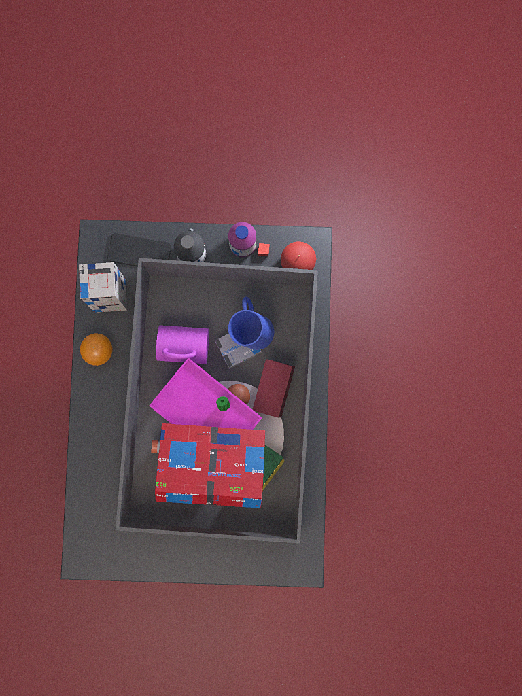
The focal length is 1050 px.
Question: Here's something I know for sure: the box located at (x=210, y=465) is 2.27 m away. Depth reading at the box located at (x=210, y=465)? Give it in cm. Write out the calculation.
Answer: Depth = 227.0 cm (your figure)
Answer: 227.0 cm
